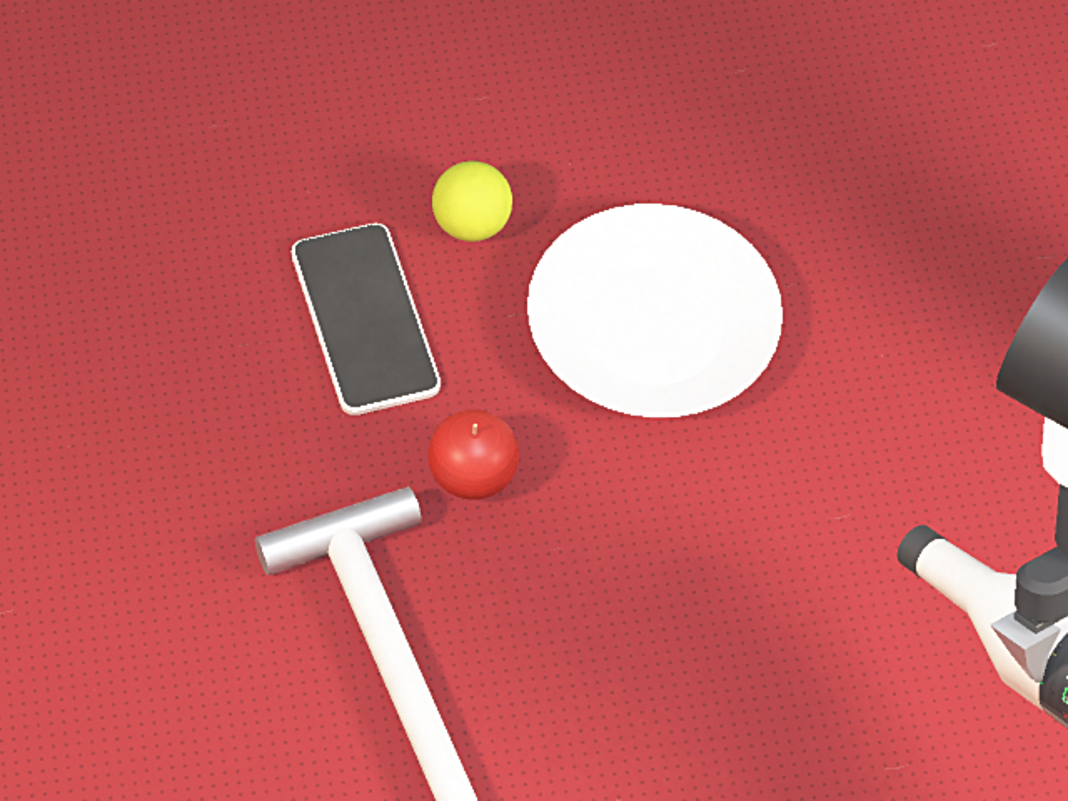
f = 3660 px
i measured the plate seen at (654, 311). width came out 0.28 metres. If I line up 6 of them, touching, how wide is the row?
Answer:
1.68 metres
